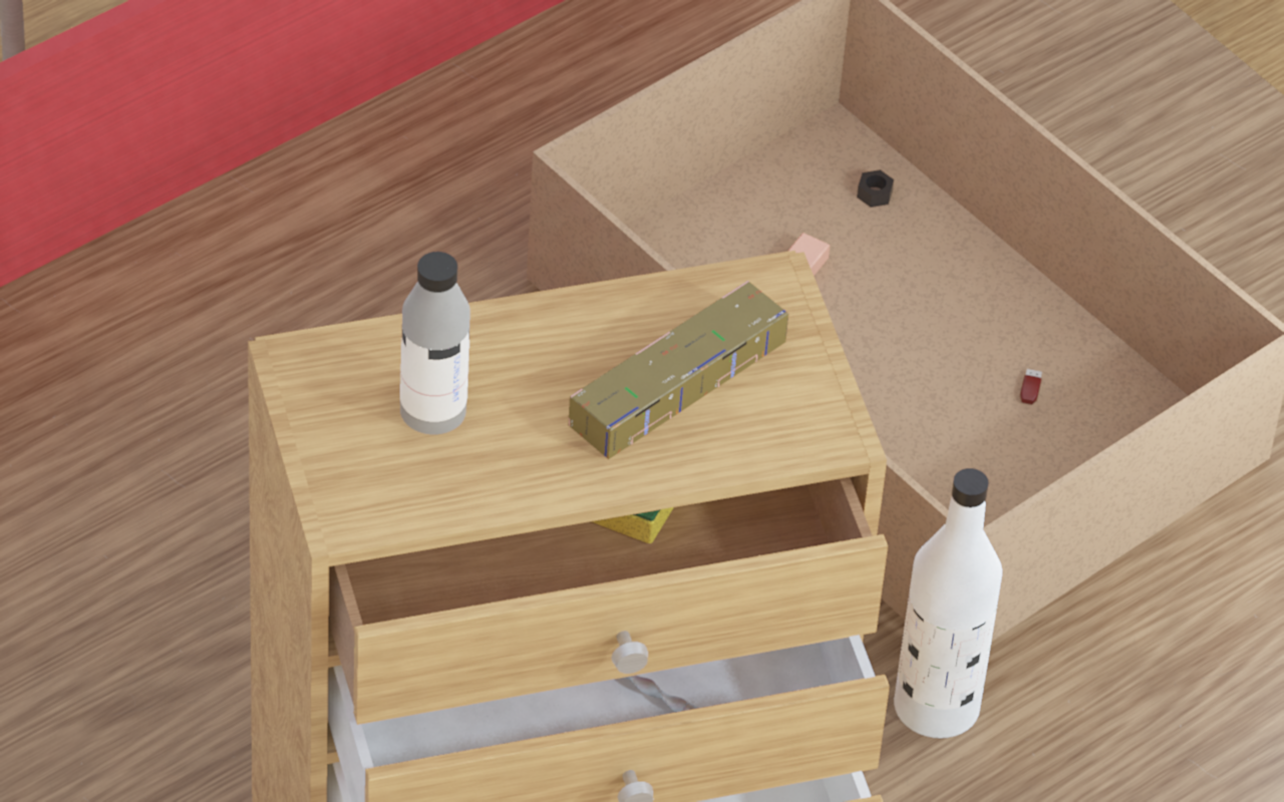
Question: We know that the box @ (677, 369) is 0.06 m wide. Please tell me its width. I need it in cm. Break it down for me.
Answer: Real size: about 6.0 cm (as stated)
Answer: 6.0 cm
